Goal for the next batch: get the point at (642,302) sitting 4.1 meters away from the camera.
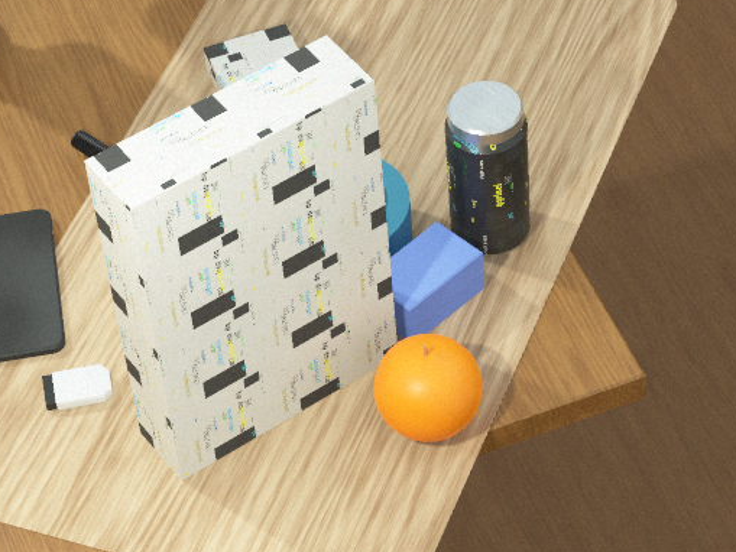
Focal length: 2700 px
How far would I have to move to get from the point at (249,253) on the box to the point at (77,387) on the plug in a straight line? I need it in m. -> roughly 0.23 meters
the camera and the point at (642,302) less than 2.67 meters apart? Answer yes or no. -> no
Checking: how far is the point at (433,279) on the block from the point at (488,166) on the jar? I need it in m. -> roughly 0.09 meters
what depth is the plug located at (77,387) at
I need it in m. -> roughly 2.02 meters
